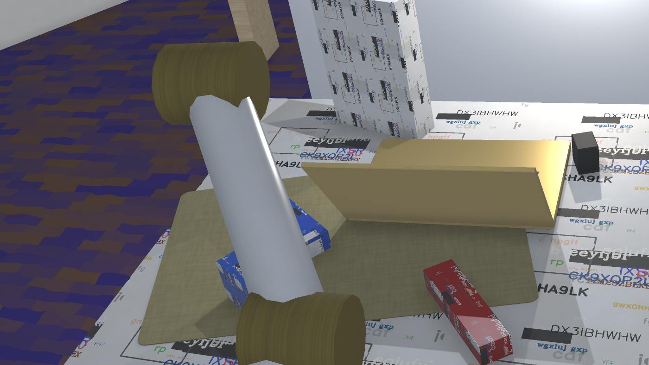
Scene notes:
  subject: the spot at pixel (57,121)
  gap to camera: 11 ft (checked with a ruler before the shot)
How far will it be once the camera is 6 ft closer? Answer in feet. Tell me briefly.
That comes to 5 ft.
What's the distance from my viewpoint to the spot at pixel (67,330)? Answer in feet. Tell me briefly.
The spot at pixel (67,330) sits 7.8 ft from the camera.
